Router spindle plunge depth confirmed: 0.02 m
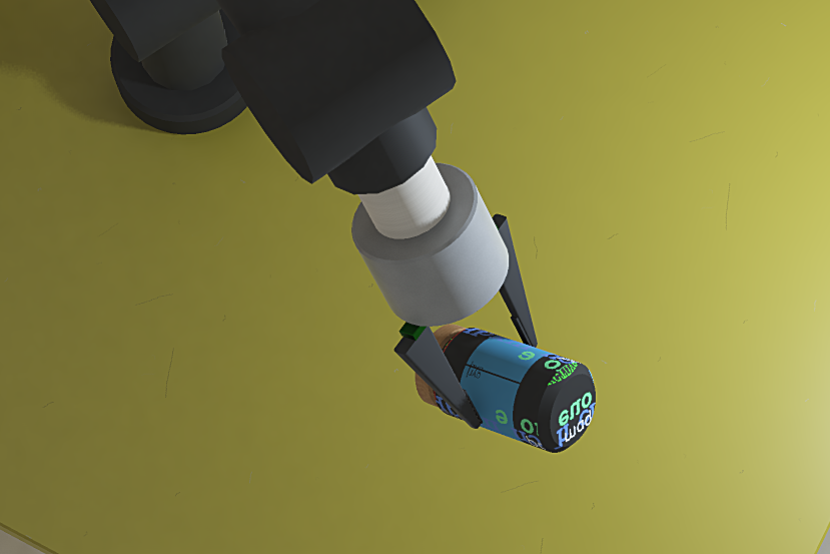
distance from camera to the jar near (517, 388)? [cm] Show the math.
True size: about 9.6 cm
Opposite edges: (452, 369), (591, 416)
Size in the image = sqrt((591 - 452)^2 + (416 - 369)^2) = 147 px
Focal length: about 2510 px
Depth = focal length * true size / size in the image = 2510 * 9.6 / 147 = 163.9 cm
